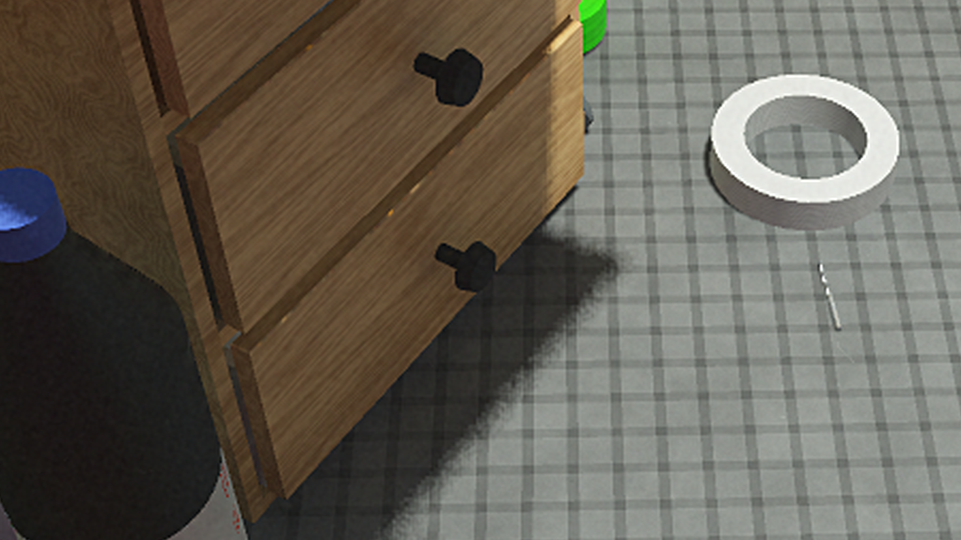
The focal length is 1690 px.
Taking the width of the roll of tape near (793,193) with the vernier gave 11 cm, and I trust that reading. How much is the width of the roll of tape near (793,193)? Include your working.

Actual span ~ 11.0 cm (as stated)
So the width is 11.0 cm.
